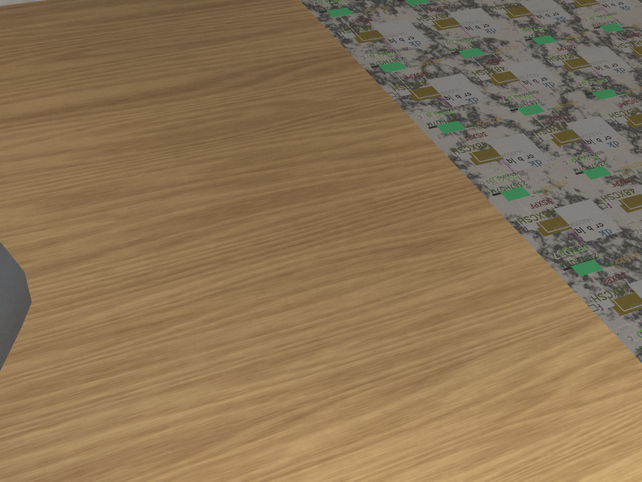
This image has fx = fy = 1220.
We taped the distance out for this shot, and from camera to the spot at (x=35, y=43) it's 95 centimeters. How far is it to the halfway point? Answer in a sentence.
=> It works out to 47.5 centimeters.
